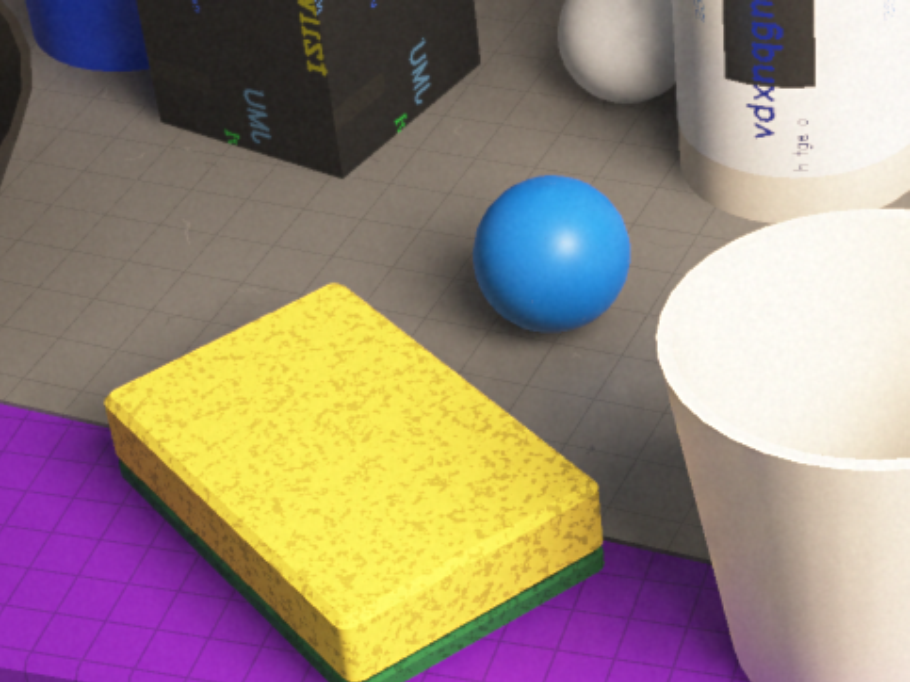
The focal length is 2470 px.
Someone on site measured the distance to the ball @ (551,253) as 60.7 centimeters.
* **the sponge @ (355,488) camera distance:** 55.7 centimeters
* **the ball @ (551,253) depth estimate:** 60.7 centimeters
